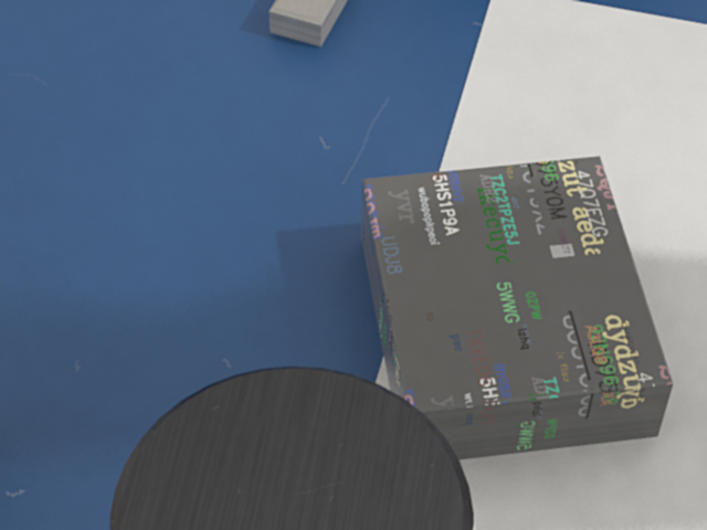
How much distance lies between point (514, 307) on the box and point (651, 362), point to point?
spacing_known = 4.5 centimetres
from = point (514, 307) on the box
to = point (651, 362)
Using the given value, 4.5 centimetres.
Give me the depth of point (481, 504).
The depth is 49.5 centimetres.
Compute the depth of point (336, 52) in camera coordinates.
It's 61.7 centimetres away.
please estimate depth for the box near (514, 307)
The depth is 50.3 centimetres.
